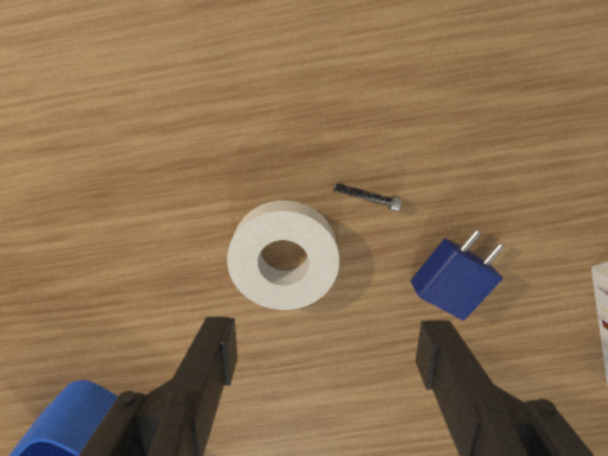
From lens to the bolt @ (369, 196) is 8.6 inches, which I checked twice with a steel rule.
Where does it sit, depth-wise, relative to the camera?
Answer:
8.6 inches
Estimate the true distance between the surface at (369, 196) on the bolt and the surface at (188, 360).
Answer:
approximately 5.5 inches
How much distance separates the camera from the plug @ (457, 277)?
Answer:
approximately 8.8 inches
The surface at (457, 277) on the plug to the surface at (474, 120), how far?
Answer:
approximately 3.7 inches
